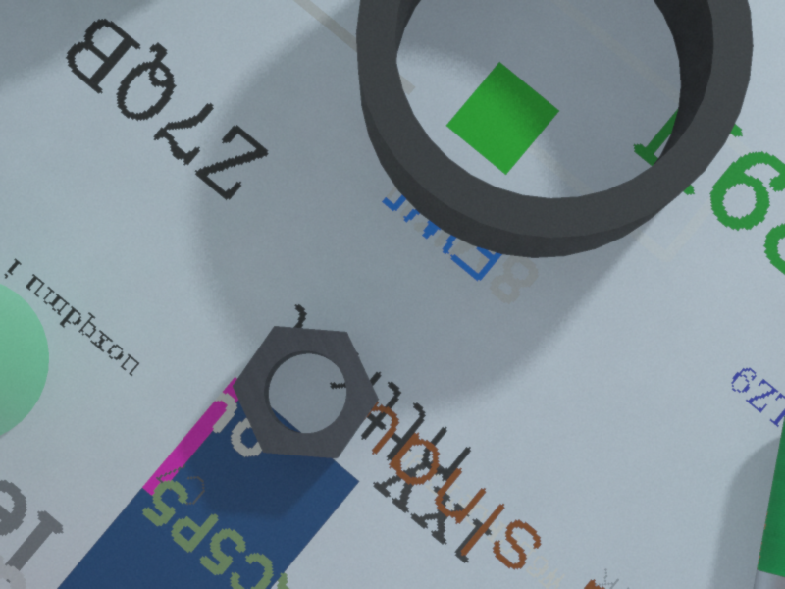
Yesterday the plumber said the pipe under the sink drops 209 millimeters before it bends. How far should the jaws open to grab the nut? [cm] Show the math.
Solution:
Depth ≈ 43.6 cm
Edge pixels: (248, 419), (363, 365)
Apparent span = √((363 − 248)² + (419 − 365)²) = 127 px
Focal length ≈ 1730 px
Actual span = depth × apparent span / focal length = 43.6 × 127 / 1730 = 3.2 cm
